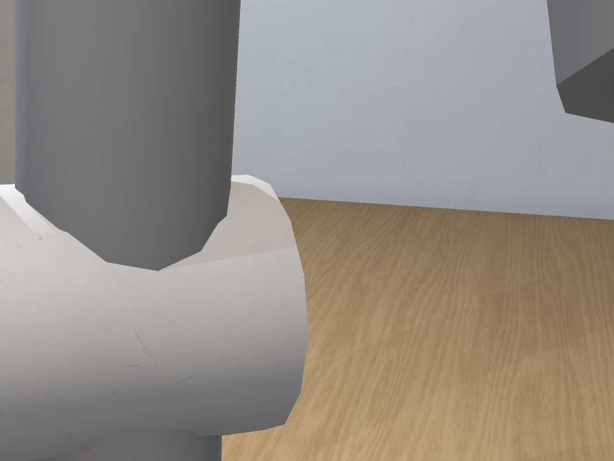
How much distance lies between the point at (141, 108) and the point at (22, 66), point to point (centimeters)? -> My estimate is 5 centimeters.
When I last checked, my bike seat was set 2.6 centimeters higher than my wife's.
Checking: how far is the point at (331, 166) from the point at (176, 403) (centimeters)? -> They're about 119.7 centimeters apart.
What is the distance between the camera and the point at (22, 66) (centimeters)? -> The depth is 42.3 centimeters.
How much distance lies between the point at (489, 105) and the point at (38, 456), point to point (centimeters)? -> 120.9 centimeters
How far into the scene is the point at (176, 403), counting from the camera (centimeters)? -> About 43.8 centimeters from the camera.
